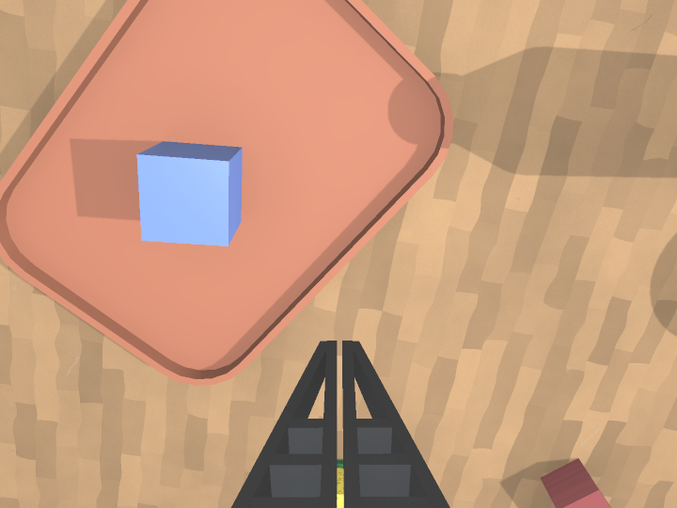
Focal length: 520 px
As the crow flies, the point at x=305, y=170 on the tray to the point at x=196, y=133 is 55mm.
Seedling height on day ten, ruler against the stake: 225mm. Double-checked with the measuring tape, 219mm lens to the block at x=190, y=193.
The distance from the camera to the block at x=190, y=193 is 219mm.
